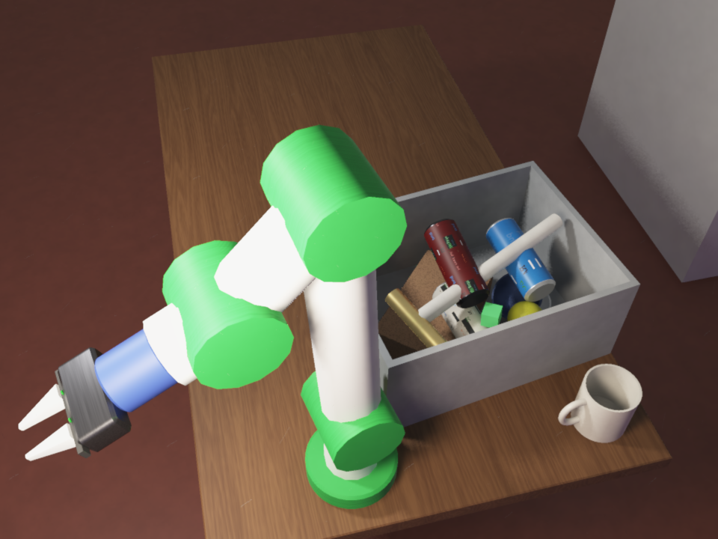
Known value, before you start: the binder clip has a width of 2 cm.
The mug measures 7.8 cm across.
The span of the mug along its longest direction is 11.4 cm.
